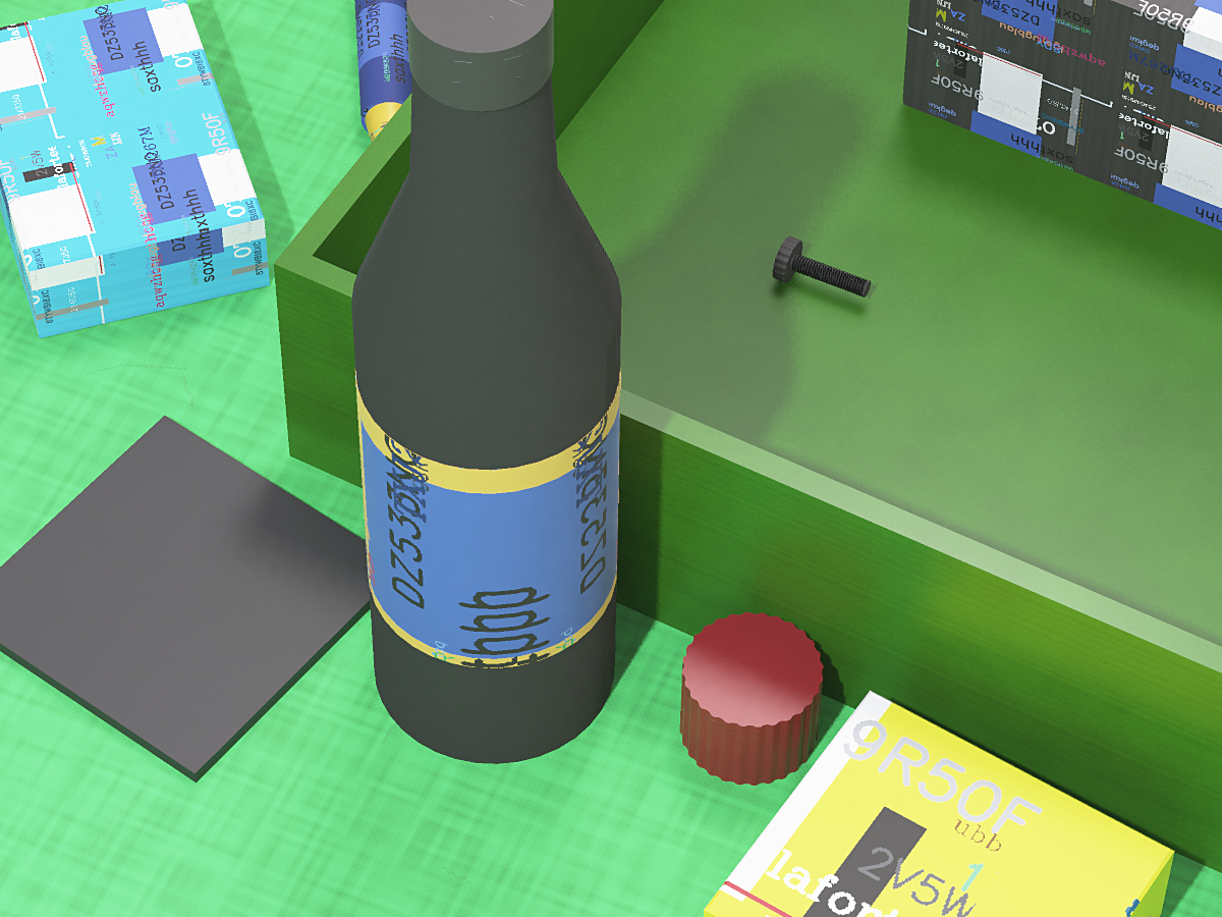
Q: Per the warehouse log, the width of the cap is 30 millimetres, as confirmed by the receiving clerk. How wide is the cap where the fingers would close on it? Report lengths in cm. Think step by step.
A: Real span ≈ 3.0 cm (given)
There's nothing to calculate: the width is 3.0 cm.
